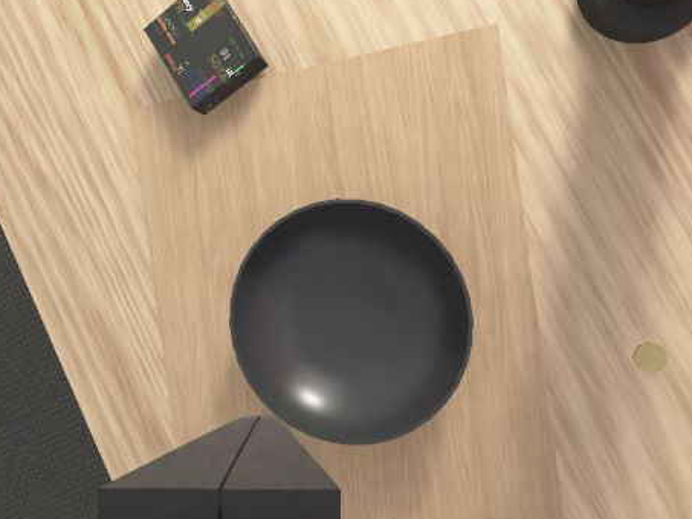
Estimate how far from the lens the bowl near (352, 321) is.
0.392 meters
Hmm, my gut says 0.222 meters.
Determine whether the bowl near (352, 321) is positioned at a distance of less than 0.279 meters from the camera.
No
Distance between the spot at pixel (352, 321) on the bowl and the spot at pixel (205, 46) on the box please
0.263 meters
